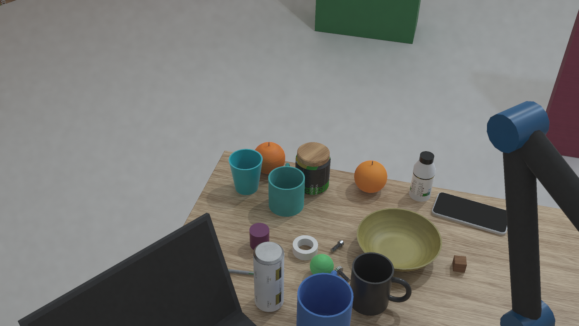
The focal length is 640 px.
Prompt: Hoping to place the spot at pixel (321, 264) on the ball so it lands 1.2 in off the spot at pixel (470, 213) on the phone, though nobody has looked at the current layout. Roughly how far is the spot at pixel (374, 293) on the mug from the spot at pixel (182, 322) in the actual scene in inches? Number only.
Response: 13

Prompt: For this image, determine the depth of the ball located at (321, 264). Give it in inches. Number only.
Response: 46.4

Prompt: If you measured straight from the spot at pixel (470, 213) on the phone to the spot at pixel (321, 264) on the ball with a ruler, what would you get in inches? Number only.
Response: 14.5

